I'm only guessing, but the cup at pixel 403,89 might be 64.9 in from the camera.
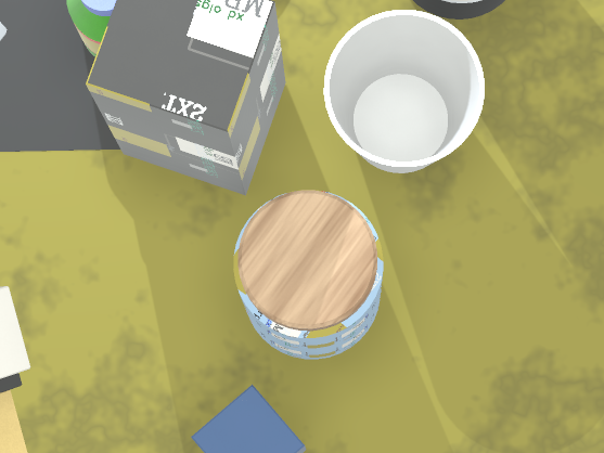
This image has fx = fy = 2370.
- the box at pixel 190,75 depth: 46.5 in
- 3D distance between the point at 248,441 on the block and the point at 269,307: 4.8 in
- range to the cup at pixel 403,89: 54.3 in
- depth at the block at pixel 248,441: 51.6 in
